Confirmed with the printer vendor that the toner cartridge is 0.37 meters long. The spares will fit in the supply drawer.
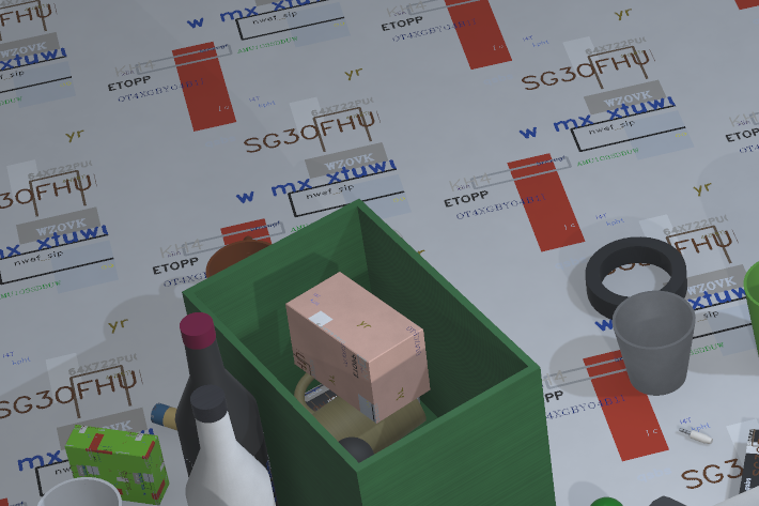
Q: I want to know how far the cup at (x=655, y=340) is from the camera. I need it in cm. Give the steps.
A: Real size: about 10.4 cm
Edge pixels: (654, 291), (654, 395)
Size in pixels = 395 - 291 = 104 px
Focal length: about 2980 px
Depth = focal length * real size / size in pixels = 2980 * 10.4 / 104 = 298.0 cm
